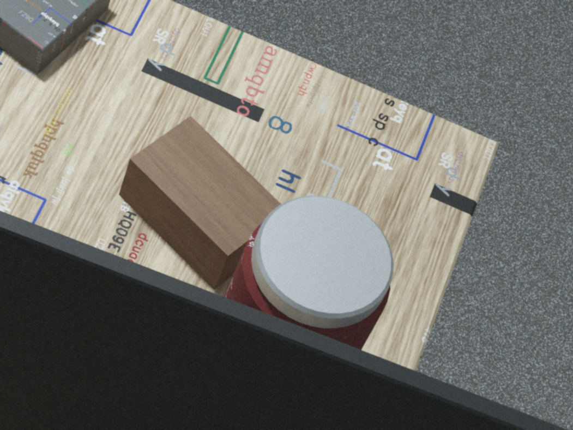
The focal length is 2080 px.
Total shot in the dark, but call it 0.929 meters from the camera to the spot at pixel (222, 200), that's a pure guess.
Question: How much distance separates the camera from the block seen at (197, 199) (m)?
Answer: Approximately 1.246 meters.

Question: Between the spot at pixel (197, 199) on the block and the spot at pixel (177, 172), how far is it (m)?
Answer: About 0.021 meters.

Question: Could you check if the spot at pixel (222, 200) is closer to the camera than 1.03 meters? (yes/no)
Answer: no

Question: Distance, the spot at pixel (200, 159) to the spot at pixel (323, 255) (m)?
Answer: They're about 0.168 meters apart.

